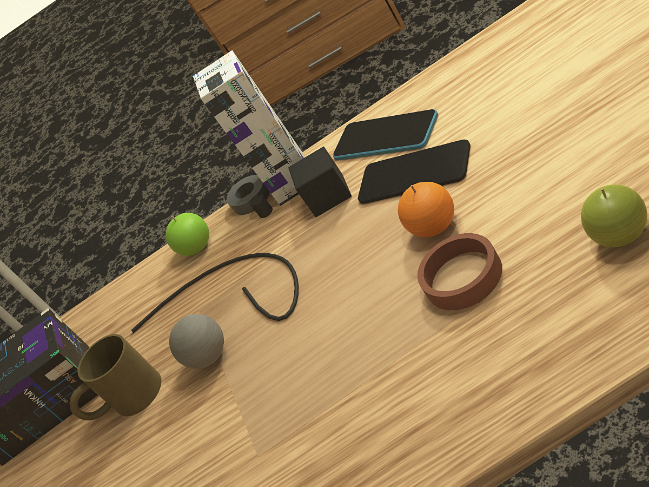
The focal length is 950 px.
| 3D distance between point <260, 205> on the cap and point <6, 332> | 2.07 m |
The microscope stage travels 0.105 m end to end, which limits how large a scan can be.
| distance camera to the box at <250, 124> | 1.246 m |
